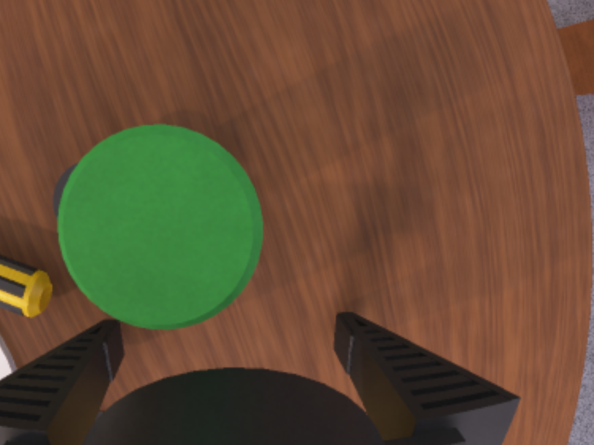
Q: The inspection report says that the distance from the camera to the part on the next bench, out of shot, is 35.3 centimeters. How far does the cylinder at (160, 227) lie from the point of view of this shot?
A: about 4.5 centimeters
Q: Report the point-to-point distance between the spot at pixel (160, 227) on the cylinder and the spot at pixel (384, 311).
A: about 11.2 centimeters
